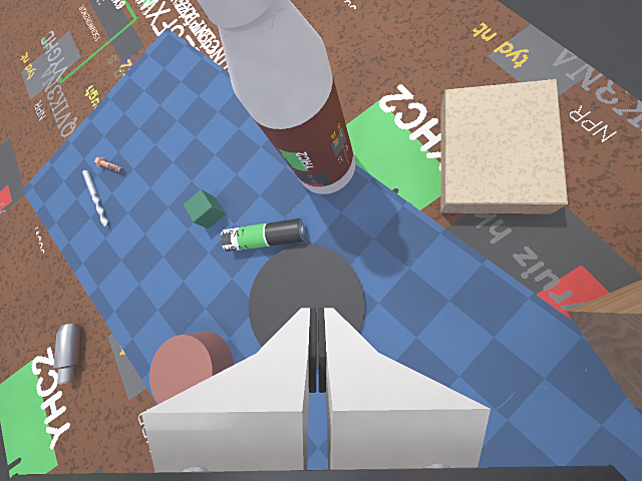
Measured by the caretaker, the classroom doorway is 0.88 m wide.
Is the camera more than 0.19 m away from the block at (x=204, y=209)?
yes

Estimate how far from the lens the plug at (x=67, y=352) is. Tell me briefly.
Maybe 0.243 m.

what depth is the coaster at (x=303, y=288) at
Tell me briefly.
0.213 m.

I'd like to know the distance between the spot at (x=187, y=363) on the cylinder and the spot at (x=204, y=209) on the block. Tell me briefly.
Just about 0.116 m.

